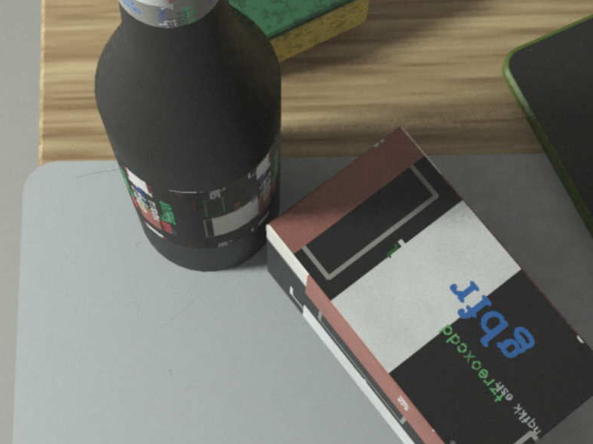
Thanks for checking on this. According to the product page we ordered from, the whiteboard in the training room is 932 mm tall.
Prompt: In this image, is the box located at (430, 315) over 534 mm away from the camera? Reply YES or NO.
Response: NO

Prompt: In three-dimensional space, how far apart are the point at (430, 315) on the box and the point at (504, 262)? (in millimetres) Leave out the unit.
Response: 33

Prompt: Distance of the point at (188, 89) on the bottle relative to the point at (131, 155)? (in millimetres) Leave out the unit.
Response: 42

